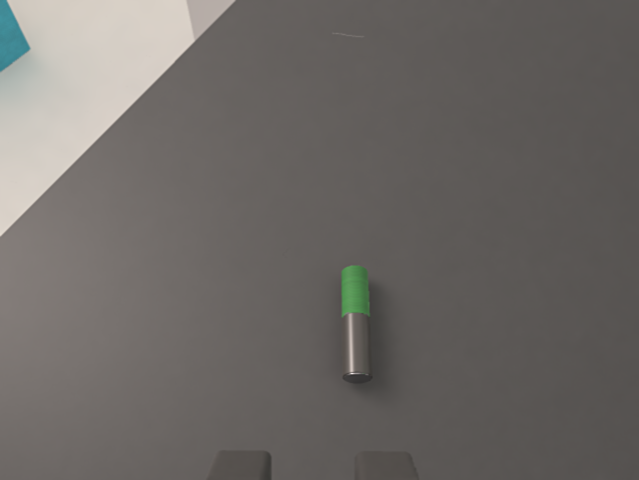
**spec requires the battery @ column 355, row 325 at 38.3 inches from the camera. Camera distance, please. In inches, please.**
7.2

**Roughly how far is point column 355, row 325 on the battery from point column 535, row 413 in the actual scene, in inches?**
2.7

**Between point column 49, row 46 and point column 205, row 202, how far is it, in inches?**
74.6

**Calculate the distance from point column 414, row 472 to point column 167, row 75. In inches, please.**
10.4

